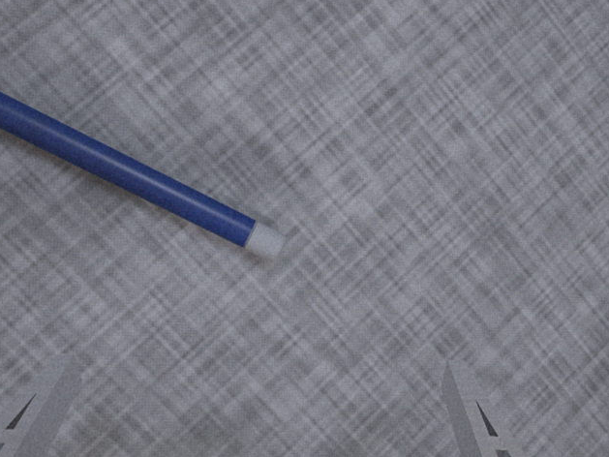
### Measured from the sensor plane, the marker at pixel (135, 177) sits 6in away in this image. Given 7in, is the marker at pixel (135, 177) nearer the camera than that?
Yes

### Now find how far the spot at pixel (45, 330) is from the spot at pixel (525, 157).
Roughly 7in

